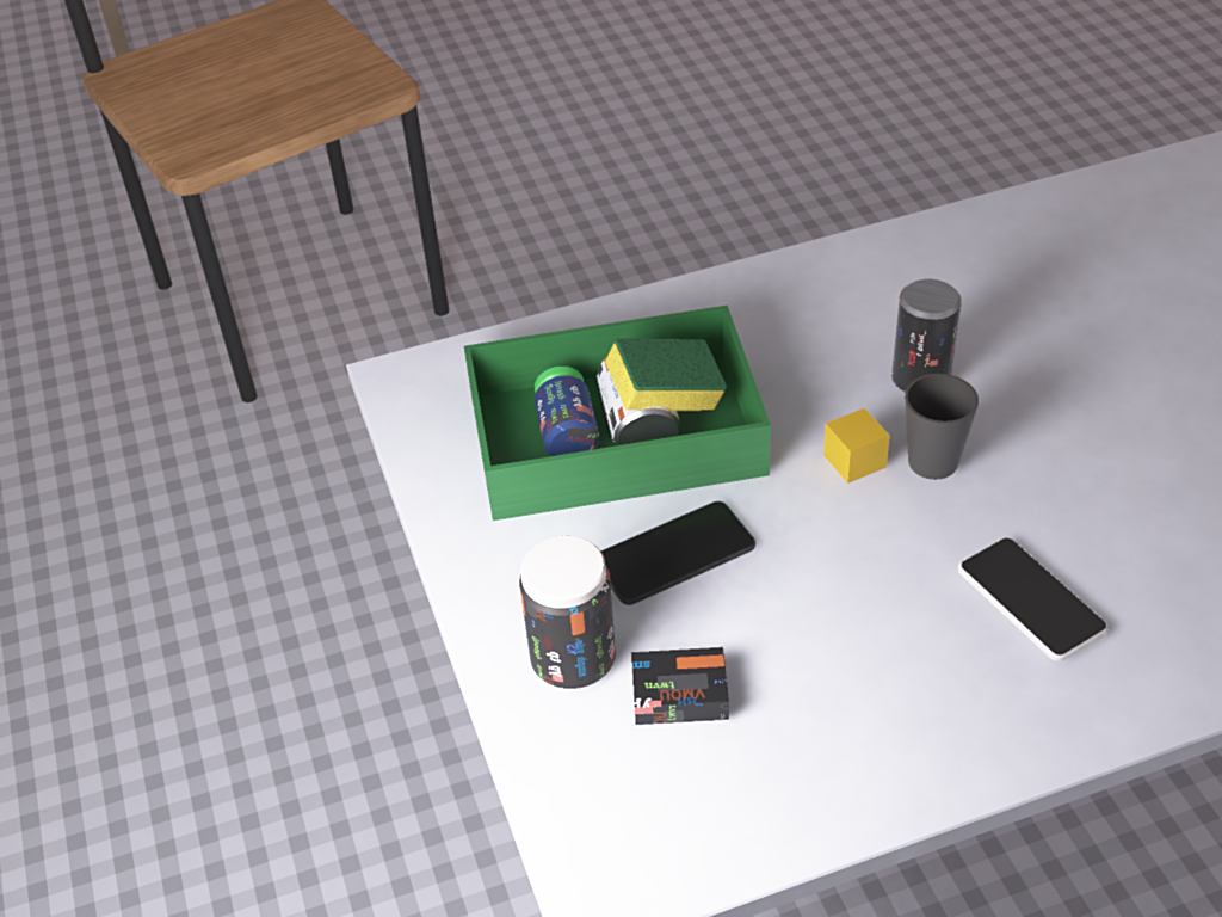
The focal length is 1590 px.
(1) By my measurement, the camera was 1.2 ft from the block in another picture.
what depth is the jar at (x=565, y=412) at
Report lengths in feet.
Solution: ~5.6 ft
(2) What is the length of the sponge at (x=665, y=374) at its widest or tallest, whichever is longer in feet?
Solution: ~0.4 ft
